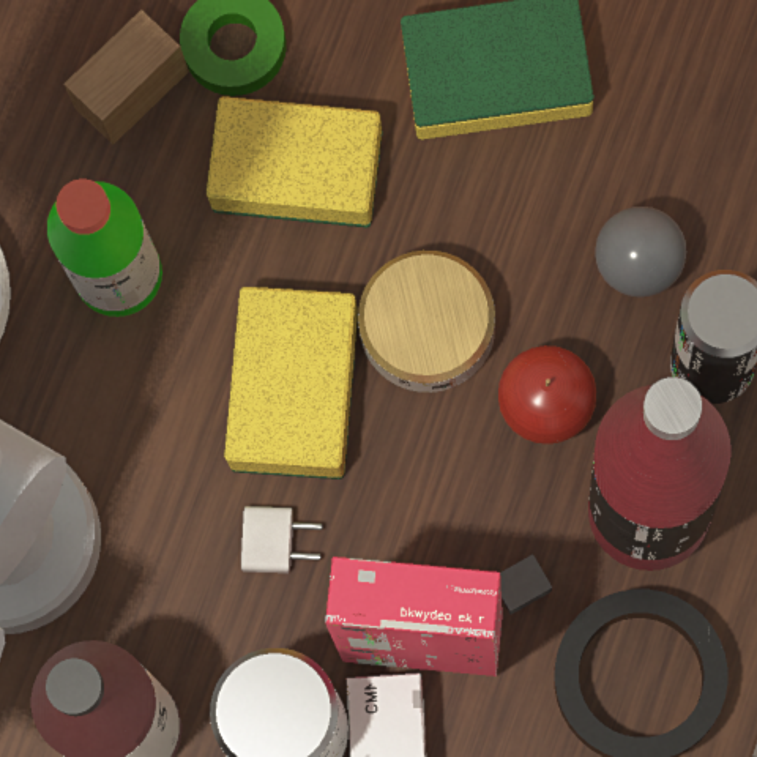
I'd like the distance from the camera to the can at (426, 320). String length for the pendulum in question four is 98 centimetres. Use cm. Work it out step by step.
True size ≈ 8.4 cm
Edges: (358, 321), (494, 321)
Apparent size = 494 − 358 = 136 px
Focal length ≈ 2940 px
Depth = focal length × true size ÷ apparent size = 2940 × 8.4 ÷ 136 = 181.6 cm
